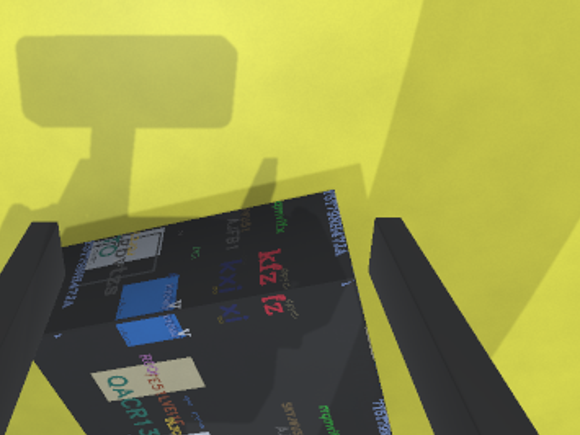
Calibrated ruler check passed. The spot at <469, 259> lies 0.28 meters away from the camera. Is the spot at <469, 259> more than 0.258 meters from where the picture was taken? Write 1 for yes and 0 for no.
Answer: 1
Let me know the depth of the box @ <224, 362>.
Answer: 0.232 meters
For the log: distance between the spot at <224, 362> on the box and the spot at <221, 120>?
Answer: 0.096 meters
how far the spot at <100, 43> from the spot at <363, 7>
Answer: 0.097 meters
